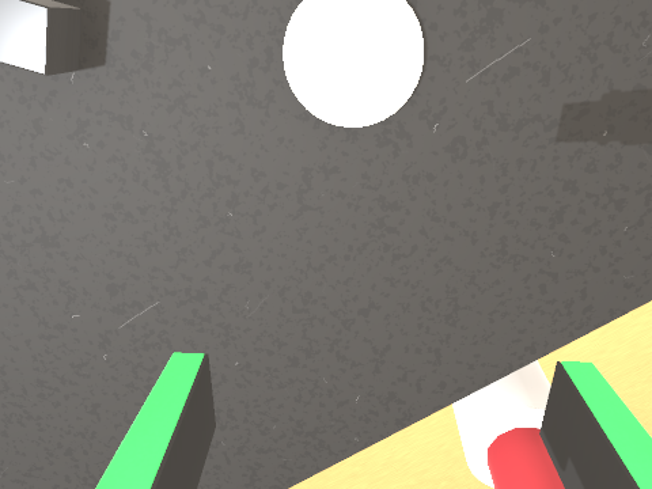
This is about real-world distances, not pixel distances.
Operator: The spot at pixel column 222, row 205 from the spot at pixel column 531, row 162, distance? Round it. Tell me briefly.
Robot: I'd say 21 centimetres.
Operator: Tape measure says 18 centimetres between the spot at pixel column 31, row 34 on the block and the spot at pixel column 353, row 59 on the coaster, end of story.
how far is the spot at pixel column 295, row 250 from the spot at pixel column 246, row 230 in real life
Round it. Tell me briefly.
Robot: 4 centimetres
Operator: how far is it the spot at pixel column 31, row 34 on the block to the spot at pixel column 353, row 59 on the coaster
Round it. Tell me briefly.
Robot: The stated value is 18 centimetres.
